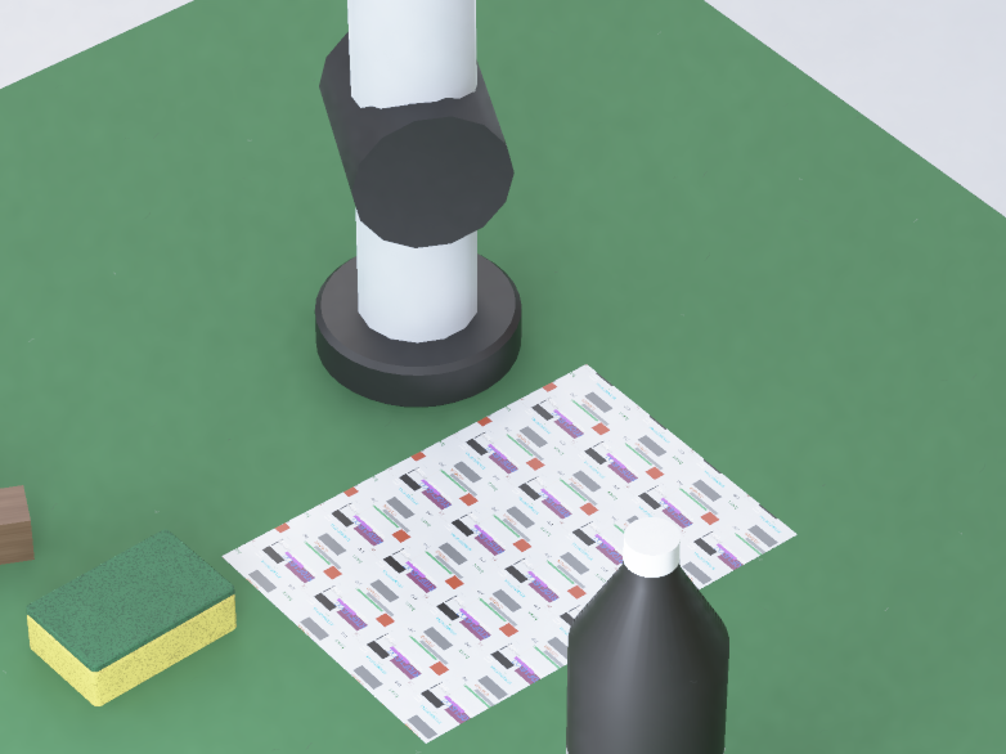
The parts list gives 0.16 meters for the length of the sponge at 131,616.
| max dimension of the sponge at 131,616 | 0.16 meters |
